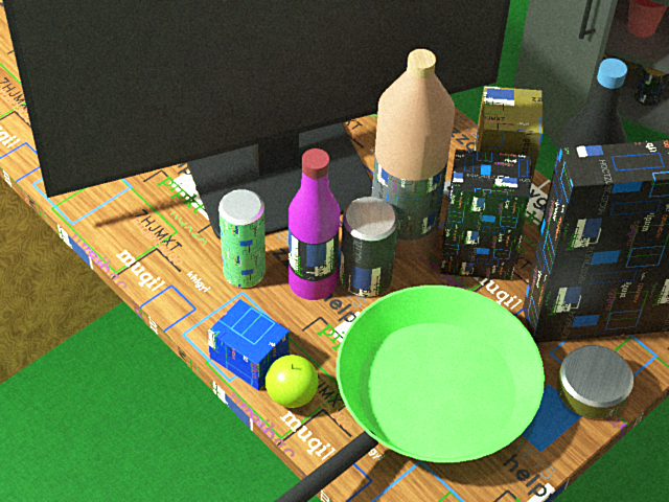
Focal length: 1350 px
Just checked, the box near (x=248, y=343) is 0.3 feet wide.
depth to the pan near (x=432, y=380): 5.9 feet
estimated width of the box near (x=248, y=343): 0.3 feet
